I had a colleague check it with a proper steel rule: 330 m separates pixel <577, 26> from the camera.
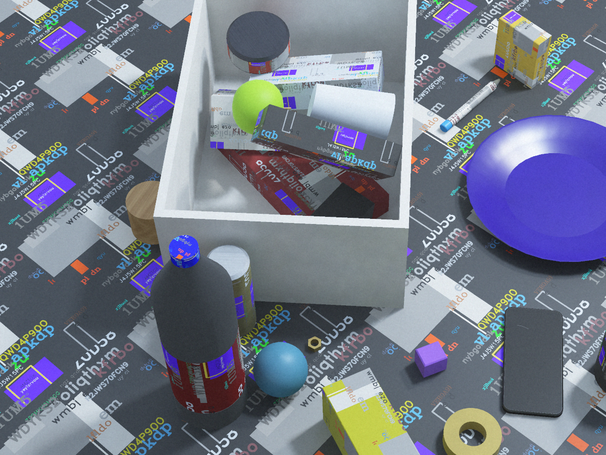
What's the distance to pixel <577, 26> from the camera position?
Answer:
I think there's been a mix-up: it looks like 1.85 m, not 330 m.
